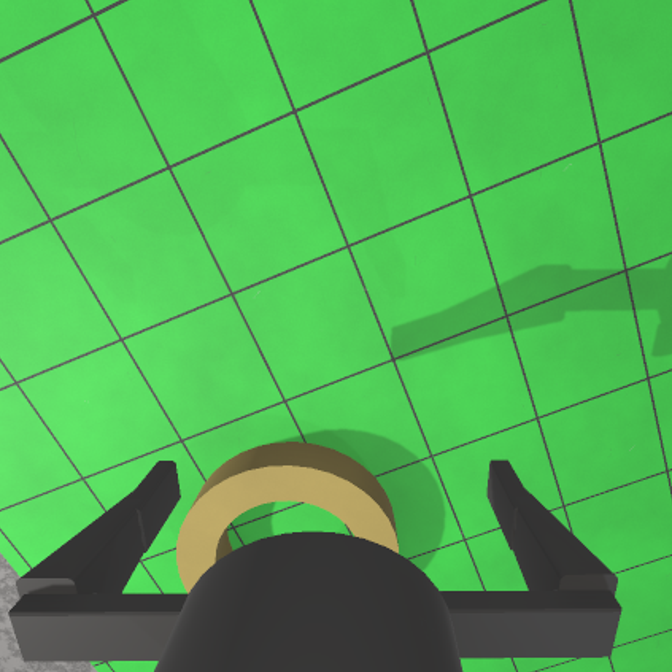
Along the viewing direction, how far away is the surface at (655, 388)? ~225 mm.
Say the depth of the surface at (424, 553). ~257 mm.
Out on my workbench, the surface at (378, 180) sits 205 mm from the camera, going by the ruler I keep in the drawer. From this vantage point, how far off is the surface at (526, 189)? ~203 mm.
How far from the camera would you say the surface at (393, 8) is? ~188 mm.
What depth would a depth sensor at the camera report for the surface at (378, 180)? 205 mm.
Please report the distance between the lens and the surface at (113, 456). ~246 mm.
